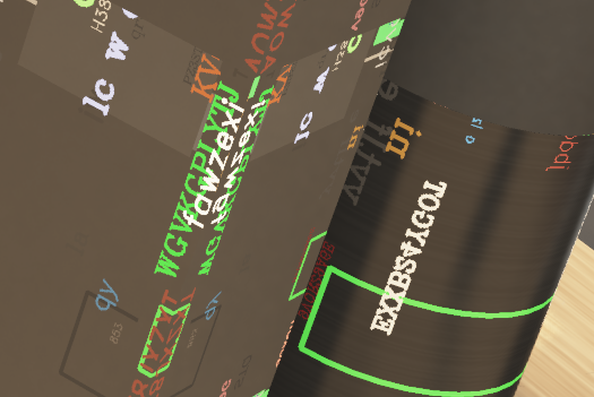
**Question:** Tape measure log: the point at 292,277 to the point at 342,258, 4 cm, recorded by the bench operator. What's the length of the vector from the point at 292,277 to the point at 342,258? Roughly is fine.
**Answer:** 4 cm

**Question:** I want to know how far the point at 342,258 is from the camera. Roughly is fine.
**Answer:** 67 cm

